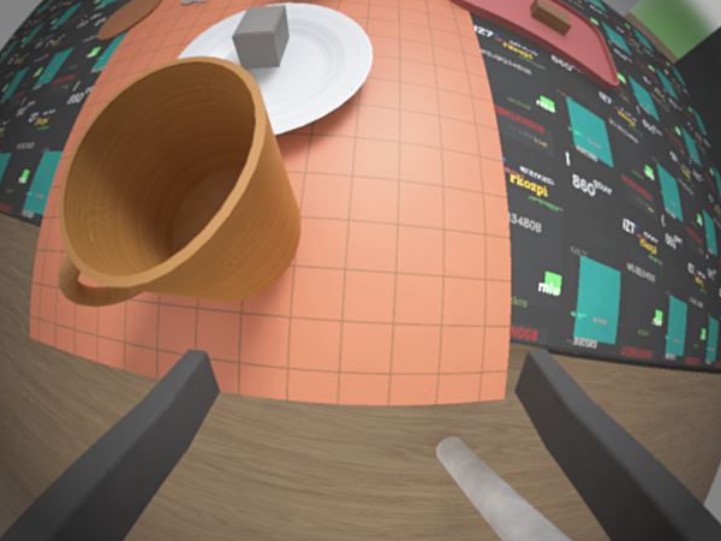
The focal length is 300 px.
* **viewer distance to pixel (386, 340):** 15.9 centimeters
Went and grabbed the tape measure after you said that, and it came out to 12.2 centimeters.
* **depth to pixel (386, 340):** 12.2 centimeters
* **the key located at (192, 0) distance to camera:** 14.4 centimeters
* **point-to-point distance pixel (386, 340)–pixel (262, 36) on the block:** 15.9 centimeters
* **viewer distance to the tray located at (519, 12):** 16.9 centimeters
